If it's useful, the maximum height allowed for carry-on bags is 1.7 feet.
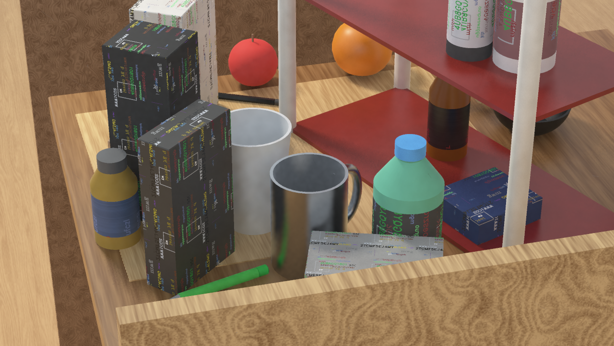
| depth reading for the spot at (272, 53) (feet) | 5.6 |
